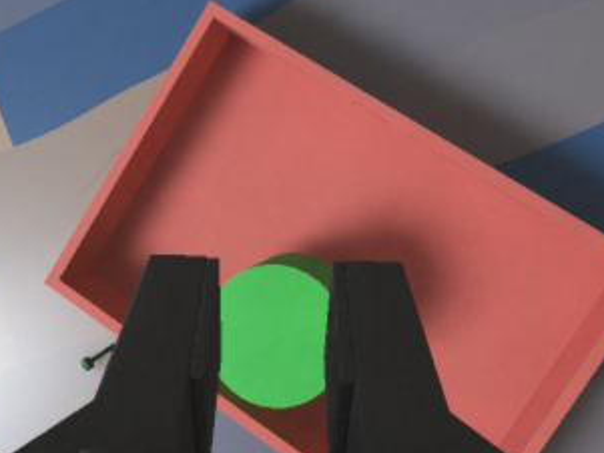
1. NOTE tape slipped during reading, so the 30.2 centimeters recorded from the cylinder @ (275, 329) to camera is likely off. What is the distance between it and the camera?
Roughly 30.4 centimeters.
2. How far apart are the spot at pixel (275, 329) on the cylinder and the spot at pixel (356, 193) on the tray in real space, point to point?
Just about 8.4 centimeters.
